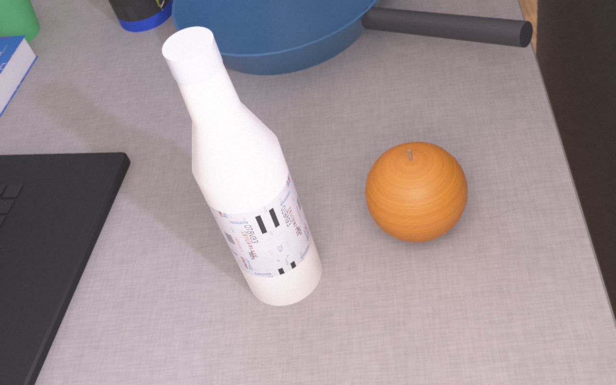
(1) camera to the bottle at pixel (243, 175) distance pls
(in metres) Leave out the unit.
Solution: 0.445
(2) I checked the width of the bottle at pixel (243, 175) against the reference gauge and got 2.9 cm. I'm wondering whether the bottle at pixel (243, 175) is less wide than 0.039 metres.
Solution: Yes
